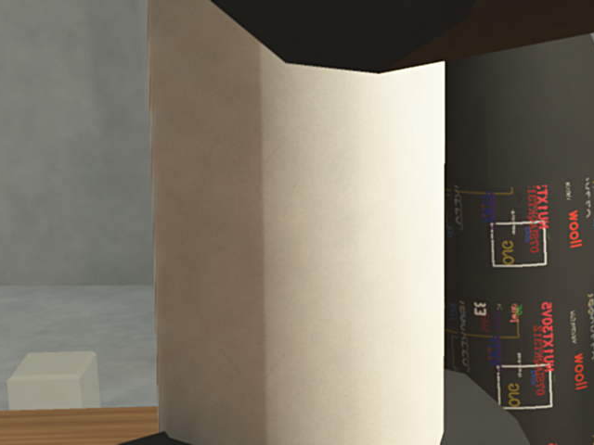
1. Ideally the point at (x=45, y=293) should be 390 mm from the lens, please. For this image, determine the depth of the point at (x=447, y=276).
Close to 1066 mm.
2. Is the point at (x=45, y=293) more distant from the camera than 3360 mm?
yep
